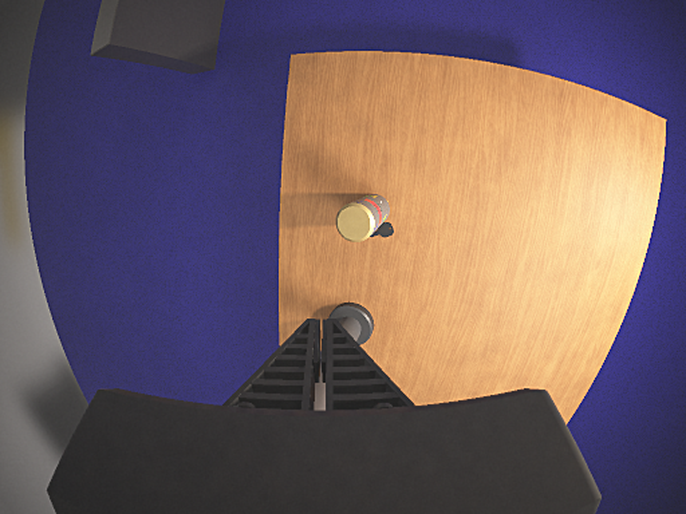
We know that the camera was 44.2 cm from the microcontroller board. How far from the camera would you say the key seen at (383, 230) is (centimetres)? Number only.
51.9
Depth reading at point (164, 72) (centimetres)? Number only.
124.3
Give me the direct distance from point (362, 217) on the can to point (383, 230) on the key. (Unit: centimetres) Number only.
13.8
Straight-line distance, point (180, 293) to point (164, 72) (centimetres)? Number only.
127.6
